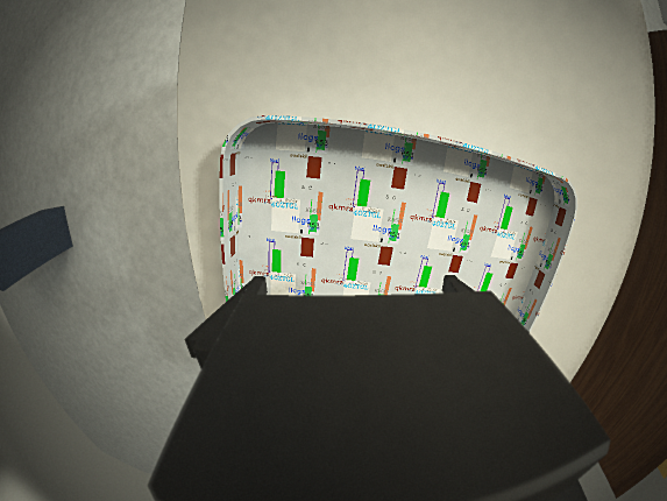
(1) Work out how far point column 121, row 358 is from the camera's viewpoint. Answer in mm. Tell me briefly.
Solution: Roughly 1540 millimeters from the viewpoint.
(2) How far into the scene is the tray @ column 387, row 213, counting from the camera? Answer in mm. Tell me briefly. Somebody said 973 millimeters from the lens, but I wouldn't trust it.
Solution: About 200 millimeters from the camera.
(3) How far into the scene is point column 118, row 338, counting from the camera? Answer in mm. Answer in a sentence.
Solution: I'd estimate 1458 millimeters.
